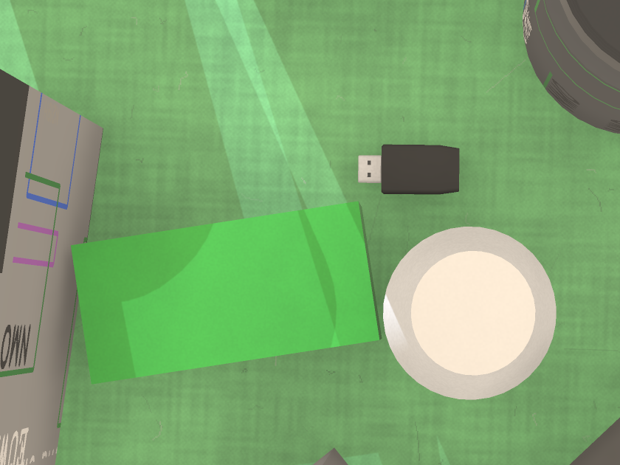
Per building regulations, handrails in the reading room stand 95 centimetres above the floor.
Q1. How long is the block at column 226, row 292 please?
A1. 8.4 centimetres

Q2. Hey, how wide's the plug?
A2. 1.5 centimetres

